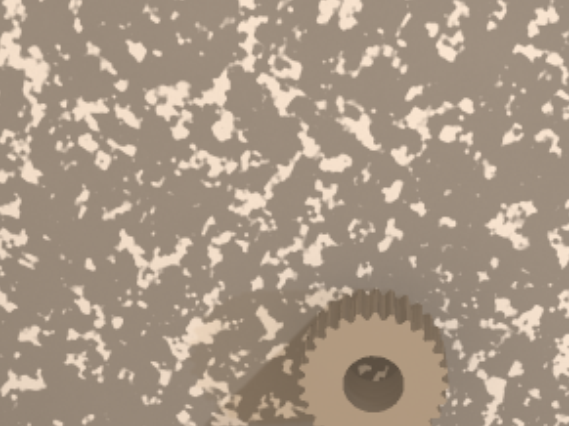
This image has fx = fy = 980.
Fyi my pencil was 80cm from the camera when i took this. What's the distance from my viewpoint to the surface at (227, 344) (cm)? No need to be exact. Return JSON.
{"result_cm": 23}

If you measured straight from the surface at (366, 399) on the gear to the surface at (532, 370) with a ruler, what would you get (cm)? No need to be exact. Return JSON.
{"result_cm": 4}

